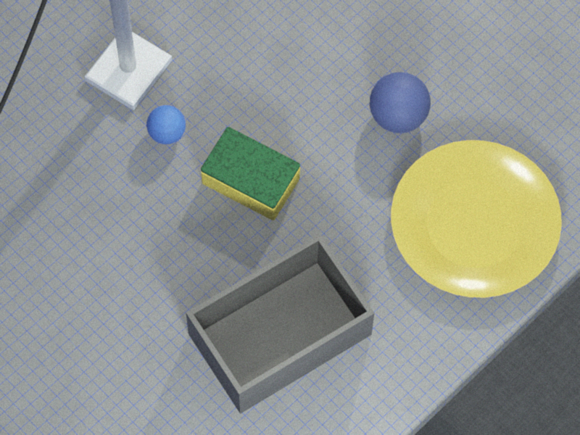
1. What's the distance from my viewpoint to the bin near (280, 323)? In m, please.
2.2 metres.
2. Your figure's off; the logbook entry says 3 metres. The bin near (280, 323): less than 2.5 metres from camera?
No.
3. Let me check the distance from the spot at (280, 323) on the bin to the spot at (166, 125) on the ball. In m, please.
0.34 metres.
